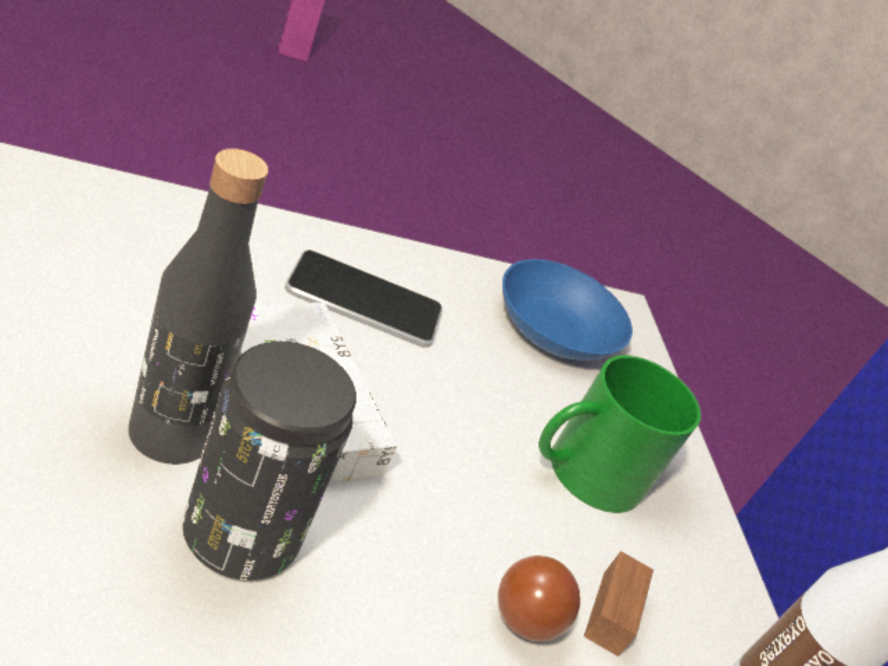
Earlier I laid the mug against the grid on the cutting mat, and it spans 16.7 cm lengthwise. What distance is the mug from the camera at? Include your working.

True size = 16.7 cm (from the question)
Endpoints: (570, 493), (664, 368)
Size in pixels = √((664 - 570)² + (493 - 368)²) = 156 px
Focal length ≈ 950 px
Depth = focal length · true size / size in pixels = 950 · 16.7 / 156 = 101.7 cm
